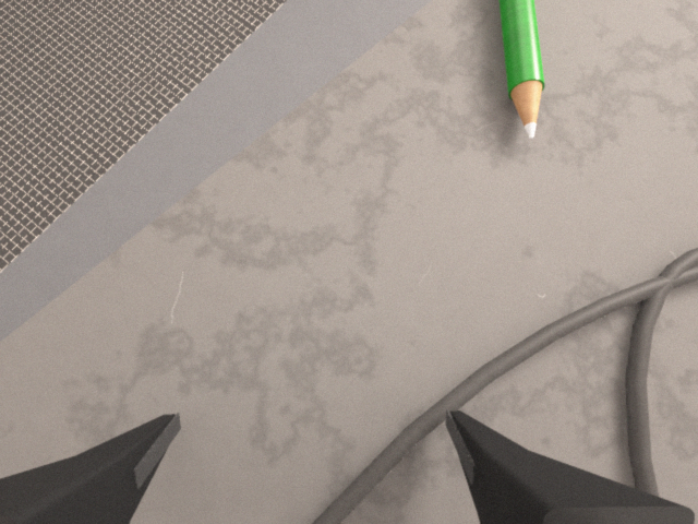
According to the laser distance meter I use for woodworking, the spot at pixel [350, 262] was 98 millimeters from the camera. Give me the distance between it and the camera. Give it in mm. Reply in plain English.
From what you told me, 98 millimeters.
